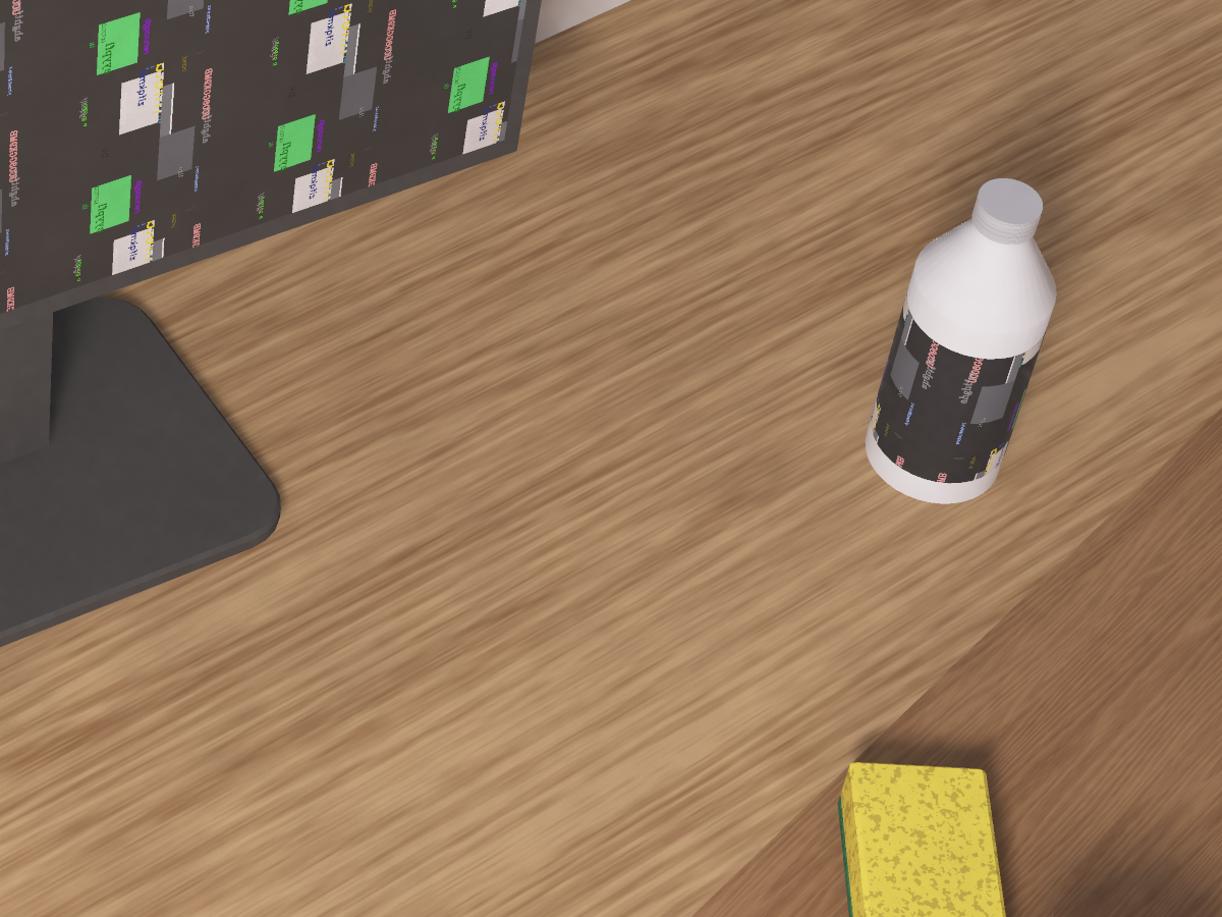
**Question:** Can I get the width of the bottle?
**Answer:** 0.07 m.

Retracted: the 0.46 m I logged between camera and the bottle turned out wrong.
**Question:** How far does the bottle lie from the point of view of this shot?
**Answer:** 1.6 m.

